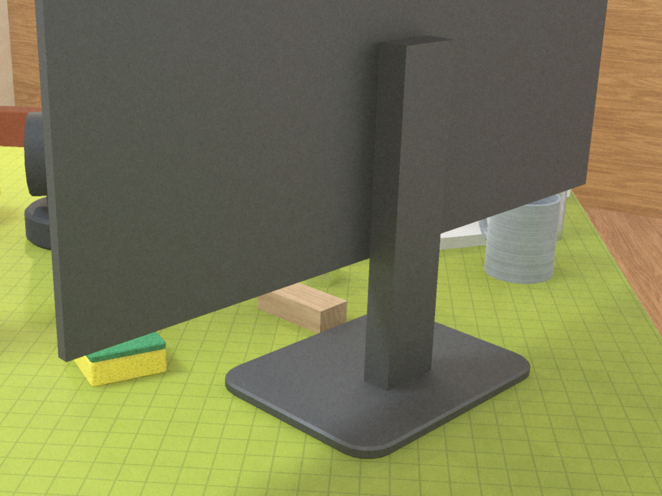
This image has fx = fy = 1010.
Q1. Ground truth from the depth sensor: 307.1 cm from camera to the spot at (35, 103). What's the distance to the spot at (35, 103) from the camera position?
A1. 307.1 cm.

